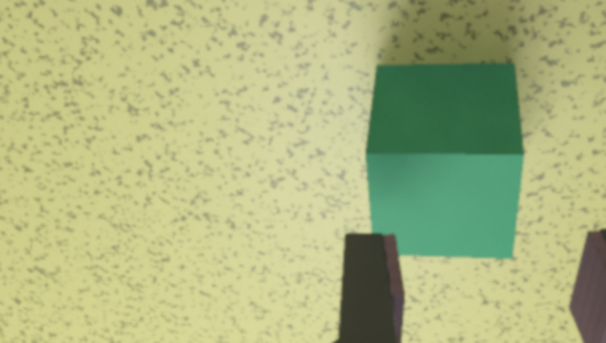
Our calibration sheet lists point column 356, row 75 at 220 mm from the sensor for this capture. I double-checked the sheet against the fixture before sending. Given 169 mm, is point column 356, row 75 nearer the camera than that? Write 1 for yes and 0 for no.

0

